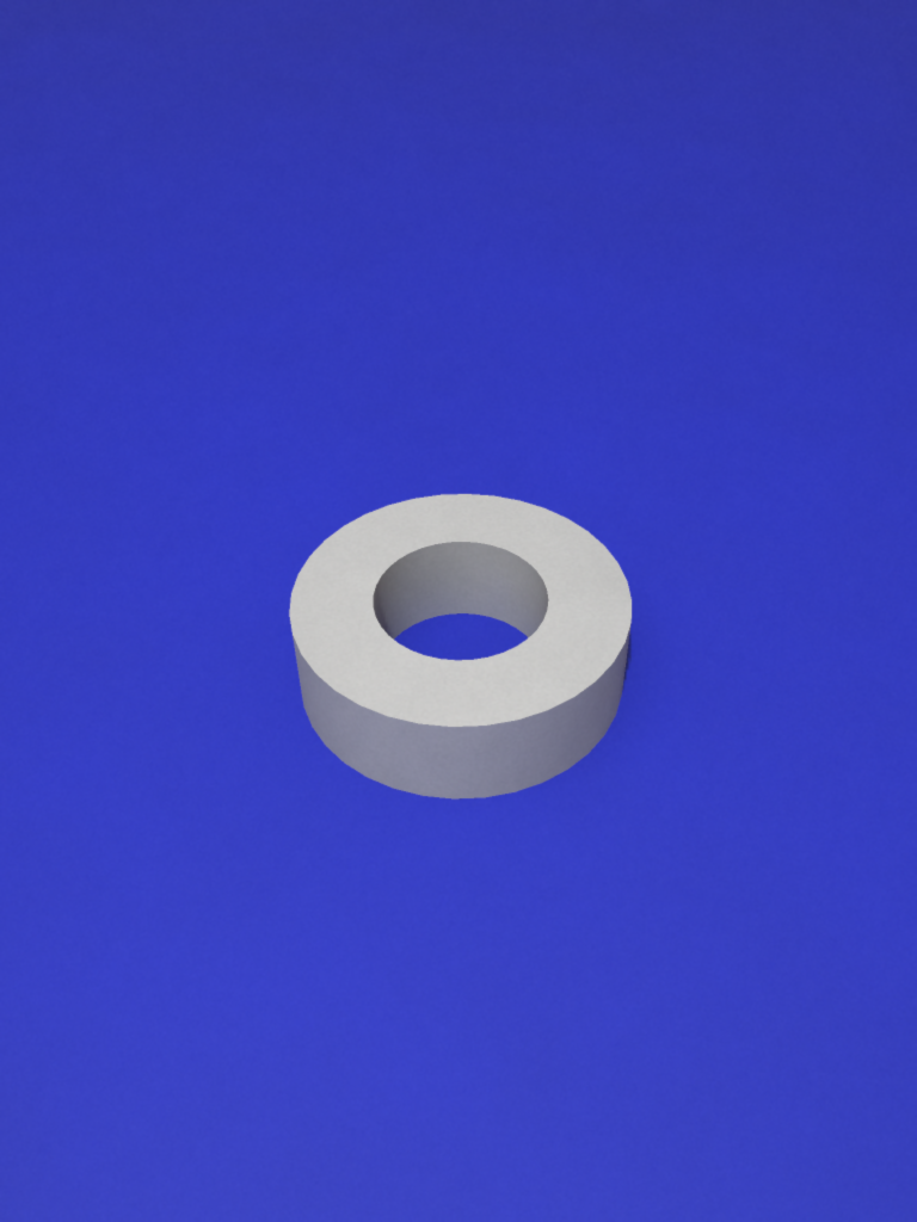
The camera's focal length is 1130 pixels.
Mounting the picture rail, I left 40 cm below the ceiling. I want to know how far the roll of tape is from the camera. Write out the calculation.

True size ≈ 5.8 cm
Edge pixels: (295, 646), (627, 646)
Apparent size = 627 - 295 = 332 px
Depth = focal length · true size / apparent size = 1130 · 5.8 / 332 = 19.7 cm
